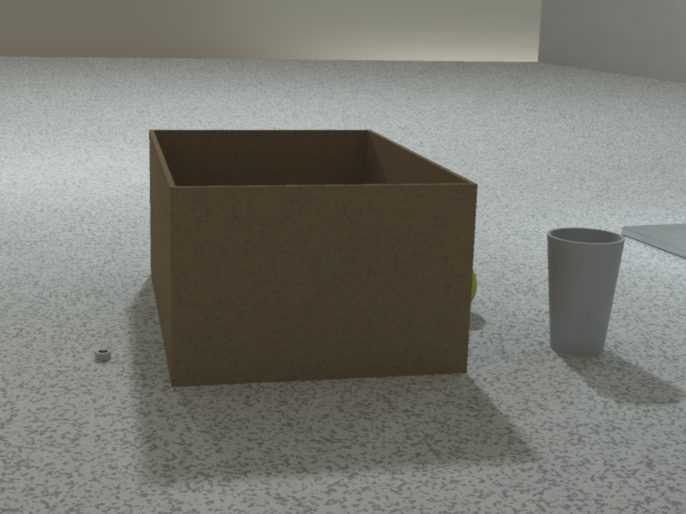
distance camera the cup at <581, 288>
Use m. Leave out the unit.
0.992
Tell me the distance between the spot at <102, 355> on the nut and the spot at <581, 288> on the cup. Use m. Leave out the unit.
0.438
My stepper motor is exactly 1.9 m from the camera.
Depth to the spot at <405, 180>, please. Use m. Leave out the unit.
1.12
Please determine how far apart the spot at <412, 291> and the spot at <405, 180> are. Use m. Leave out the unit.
0.219
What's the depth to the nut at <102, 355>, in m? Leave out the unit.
0.961
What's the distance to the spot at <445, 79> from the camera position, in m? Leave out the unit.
4.493
